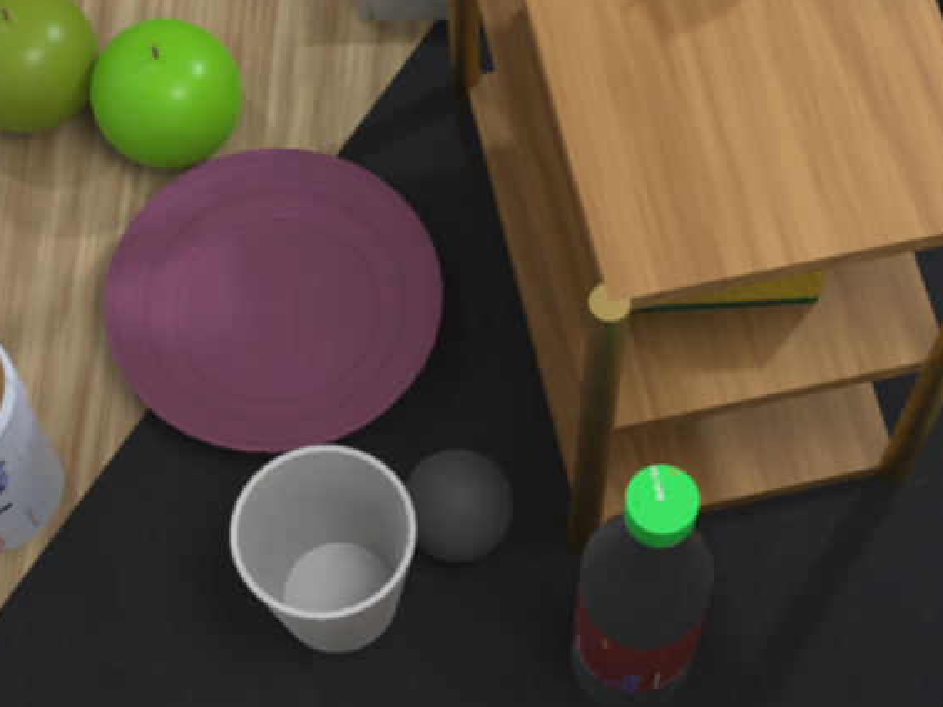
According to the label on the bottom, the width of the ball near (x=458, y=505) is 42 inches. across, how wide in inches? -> I think there's been a mix-up: it looks like 1.9 inches, not 42 inches.
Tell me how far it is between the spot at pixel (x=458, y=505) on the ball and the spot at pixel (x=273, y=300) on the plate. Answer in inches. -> around 7 inches
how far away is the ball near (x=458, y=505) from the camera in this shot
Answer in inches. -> around 41.3 inches
